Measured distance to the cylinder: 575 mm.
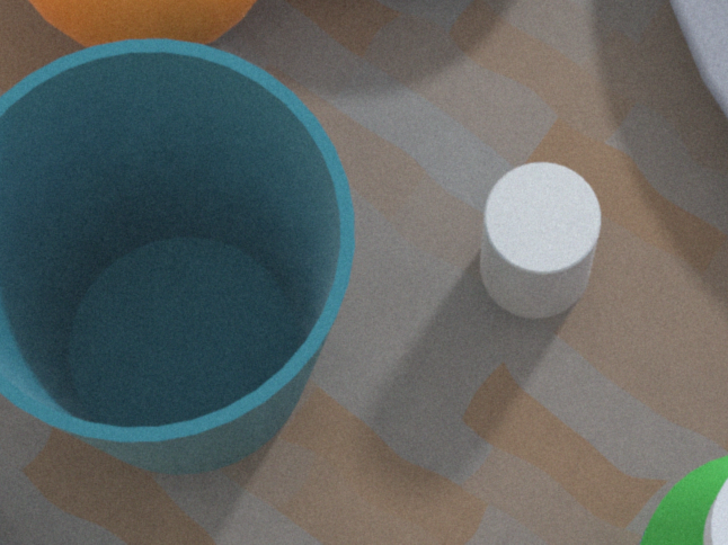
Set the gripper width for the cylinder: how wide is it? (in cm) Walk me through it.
Distance from the camera = 57.5 cm, as given
Edge pixels: (482, 232), (595, 248)
Span in pixels = √((595 − 482)² + (248 − 232)²) = 114 px
Focal length ≈ 2510 px
True span = distance from the camera × span in pixels / focal length = 57.5 × 114 / 2510 = 2.6 cm
